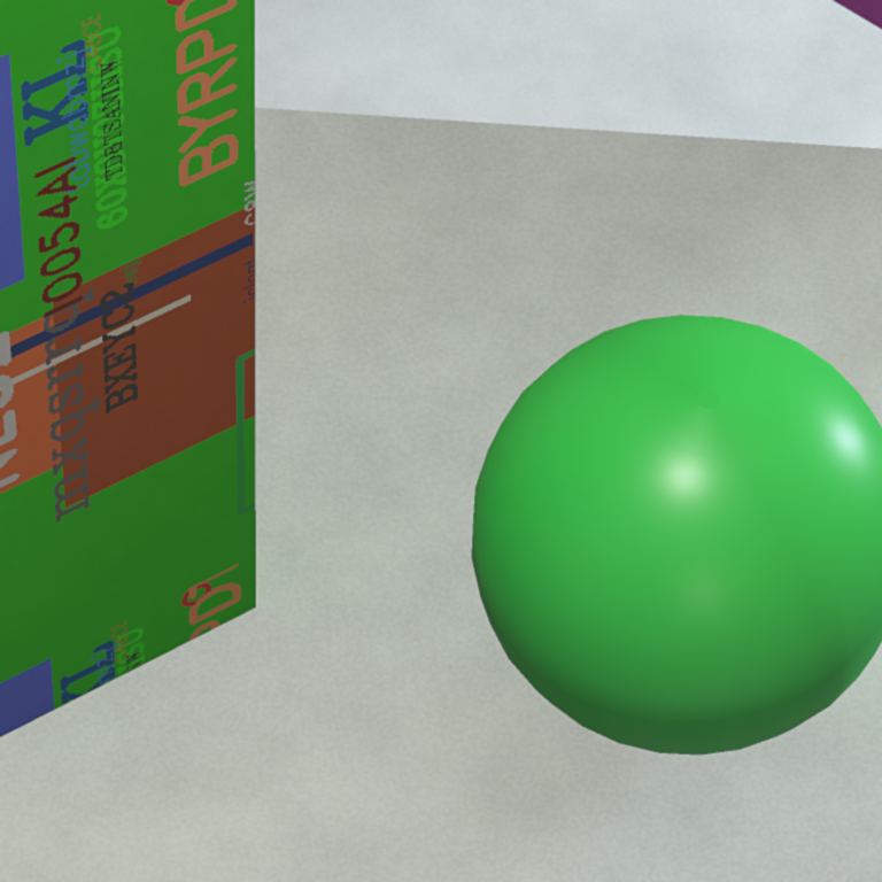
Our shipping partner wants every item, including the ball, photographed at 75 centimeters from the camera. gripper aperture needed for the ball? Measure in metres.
Approx. 0.071 m
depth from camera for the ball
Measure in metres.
Approx. 0.678 m
